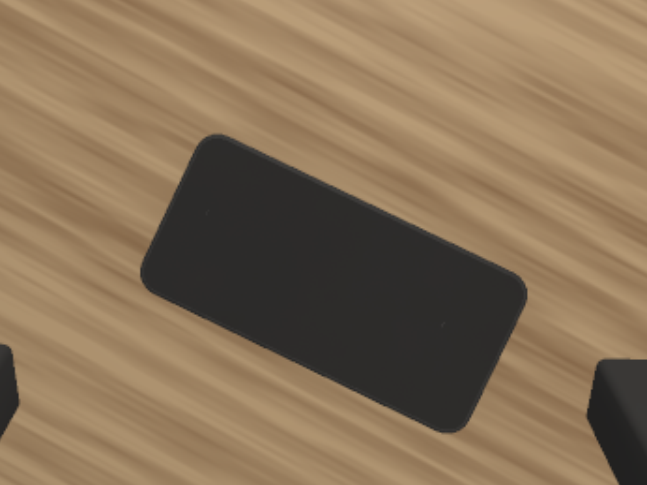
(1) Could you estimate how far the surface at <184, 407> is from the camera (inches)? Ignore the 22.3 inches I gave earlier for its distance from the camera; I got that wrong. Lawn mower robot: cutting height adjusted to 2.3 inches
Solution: around 14.4 inches
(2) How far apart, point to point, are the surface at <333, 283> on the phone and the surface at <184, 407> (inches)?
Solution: around 3.5 inches
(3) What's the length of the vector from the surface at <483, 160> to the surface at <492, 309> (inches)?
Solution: around 2.6 inches
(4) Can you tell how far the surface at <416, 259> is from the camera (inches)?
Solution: around 13.8 inches
